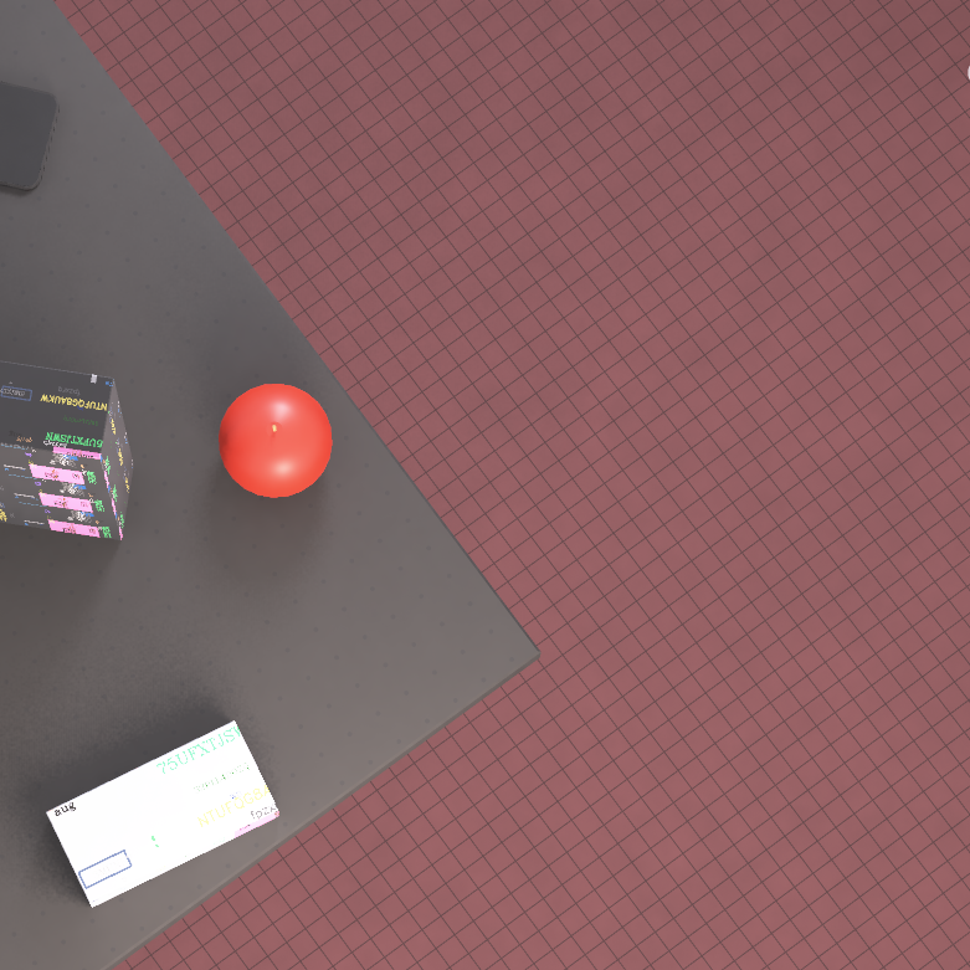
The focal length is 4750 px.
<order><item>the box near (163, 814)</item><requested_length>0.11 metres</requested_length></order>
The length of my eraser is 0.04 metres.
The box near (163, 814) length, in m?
0.15 metres
